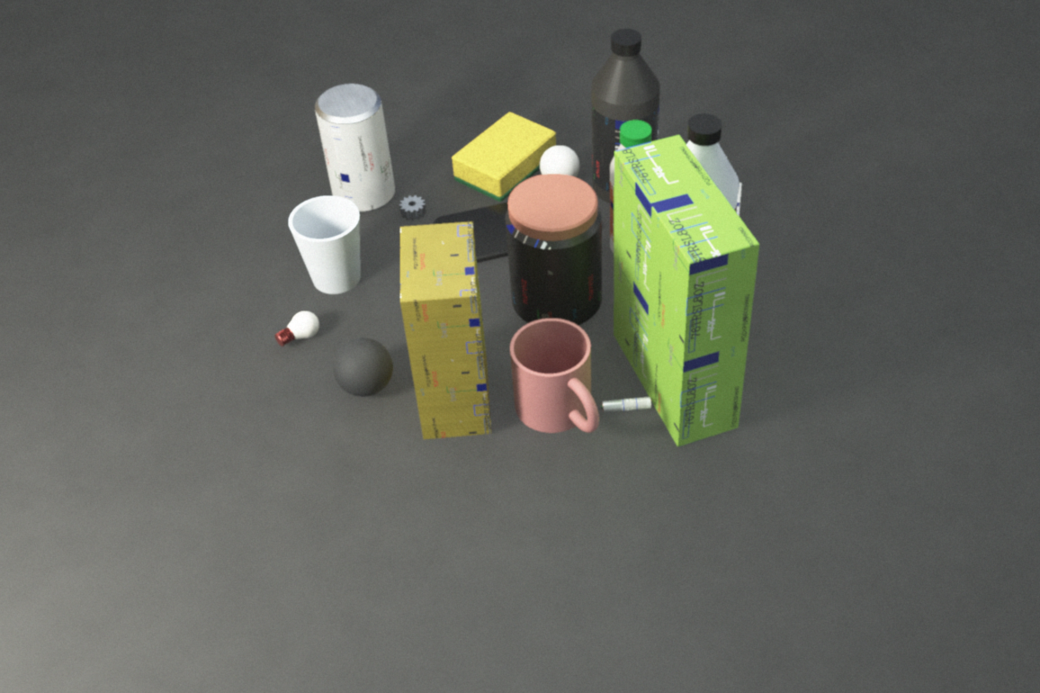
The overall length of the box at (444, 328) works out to 0.19 meters.
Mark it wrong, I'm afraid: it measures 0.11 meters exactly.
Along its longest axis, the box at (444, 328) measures 0.11 meters.
